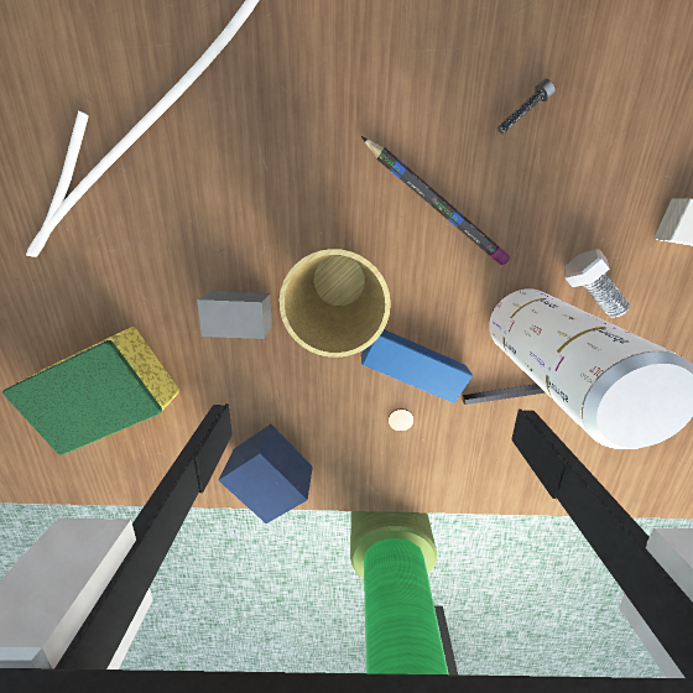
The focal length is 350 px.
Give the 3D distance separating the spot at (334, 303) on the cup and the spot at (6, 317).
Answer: 27.4 centimetres.
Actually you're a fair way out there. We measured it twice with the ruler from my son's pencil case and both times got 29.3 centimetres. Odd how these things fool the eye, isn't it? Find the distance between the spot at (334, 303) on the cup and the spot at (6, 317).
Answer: 29.3 centimetres.
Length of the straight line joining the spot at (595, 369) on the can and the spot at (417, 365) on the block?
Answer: 13.9 centimetres.
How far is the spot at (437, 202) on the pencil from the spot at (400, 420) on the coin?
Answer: 19.8 centimetres.
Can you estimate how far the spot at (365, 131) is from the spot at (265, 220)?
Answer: 9.9 centimetres.
